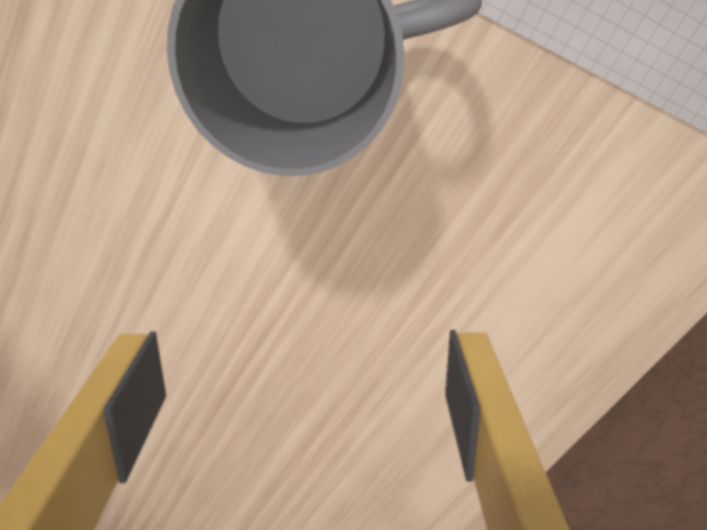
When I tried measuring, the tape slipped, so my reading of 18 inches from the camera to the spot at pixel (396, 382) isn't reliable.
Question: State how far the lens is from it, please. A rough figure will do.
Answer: The distance from the camera to the spot at pixel (396, 382) is 15 inches.

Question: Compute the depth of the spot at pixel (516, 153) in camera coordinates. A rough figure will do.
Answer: The camera sees the spot at pixel (516, 153) at a depth of 13 inches.

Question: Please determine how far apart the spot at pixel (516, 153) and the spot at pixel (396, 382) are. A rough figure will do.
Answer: Measured in 3D, the distance from the spot at pixel (516, 153) to the spot at pixel (396, 382) is 7 inches.

